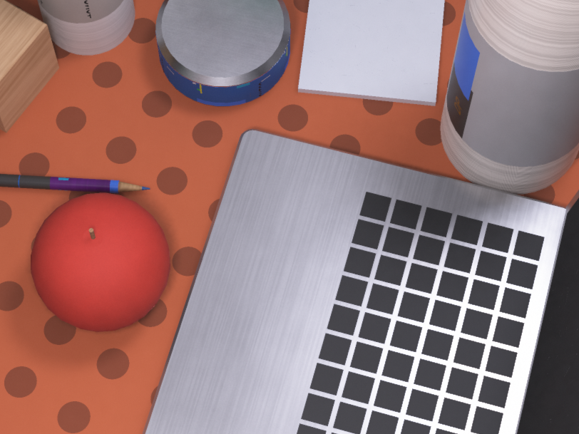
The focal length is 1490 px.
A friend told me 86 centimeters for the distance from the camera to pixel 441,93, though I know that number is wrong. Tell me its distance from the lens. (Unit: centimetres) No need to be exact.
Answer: around 95 centimeters
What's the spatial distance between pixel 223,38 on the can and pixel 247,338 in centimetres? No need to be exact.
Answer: around 19 centimeters
